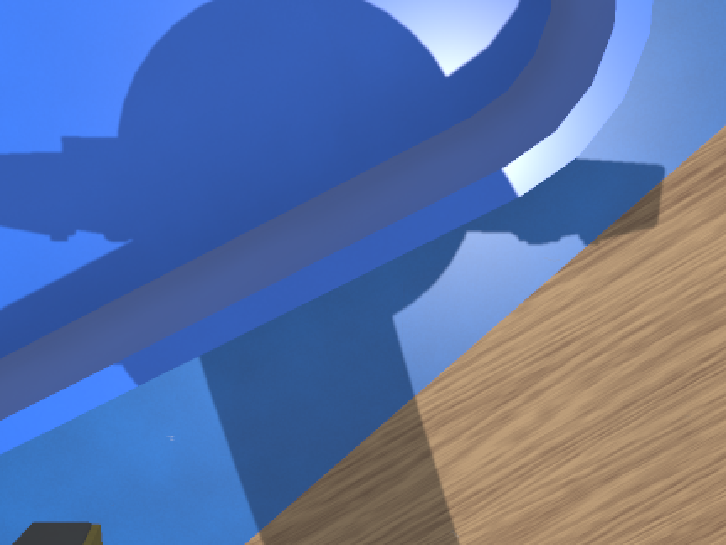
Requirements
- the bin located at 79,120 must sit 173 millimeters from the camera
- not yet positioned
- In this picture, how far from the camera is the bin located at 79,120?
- 231 millimeters
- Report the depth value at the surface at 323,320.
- 255 millimeters
